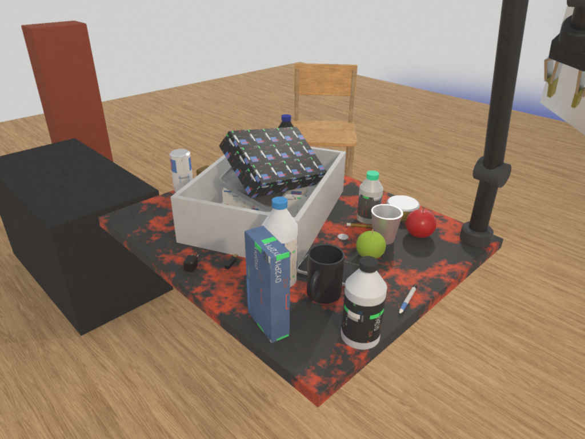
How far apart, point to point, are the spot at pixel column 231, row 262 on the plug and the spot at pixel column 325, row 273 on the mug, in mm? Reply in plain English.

About 237 mm.

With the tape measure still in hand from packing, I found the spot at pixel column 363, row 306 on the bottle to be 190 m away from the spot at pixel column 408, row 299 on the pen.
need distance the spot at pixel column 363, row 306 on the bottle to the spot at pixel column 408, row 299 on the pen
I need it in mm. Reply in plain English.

Roughly 190 mm. The 190 m figure must have the wrong number or unit.

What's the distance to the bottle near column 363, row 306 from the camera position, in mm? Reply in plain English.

It's about 764 mm away.

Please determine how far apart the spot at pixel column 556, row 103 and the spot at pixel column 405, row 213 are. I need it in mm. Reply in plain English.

Looks like 4768 mm.

